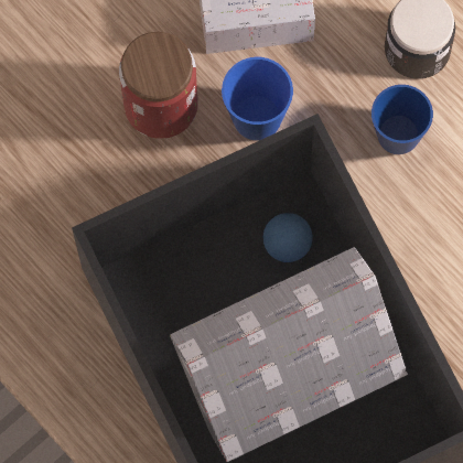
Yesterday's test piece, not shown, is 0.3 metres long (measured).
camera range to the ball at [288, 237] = 2.9 metres
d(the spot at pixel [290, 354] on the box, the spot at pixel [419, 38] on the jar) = 0.4 metres
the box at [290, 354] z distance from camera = 2.7 metres
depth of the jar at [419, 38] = 2.9 metres
